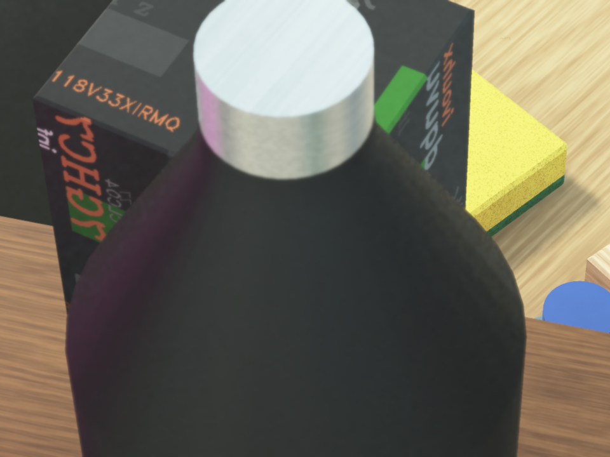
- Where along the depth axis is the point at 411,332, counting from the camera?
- 0.448 meters
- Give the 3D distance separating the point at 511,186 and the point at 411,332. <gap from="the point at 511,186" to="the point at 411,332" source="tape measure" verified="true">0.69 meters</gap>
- 0.69 meters
